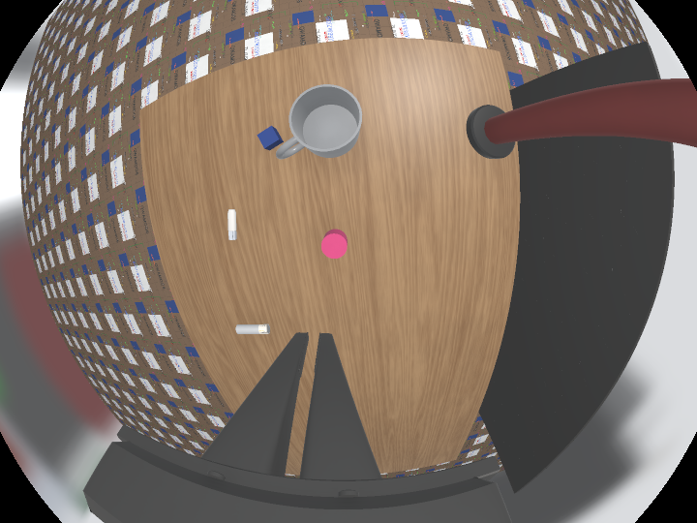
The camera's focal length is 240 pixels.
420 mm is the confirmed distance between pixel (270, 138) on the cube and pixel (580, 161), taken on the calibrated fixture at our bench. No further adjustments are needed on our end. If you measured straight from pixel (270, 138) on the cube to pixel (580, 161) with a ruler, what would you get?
420 mm

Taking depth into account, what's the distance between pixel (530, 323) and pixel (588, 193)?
Roughly 292 mm

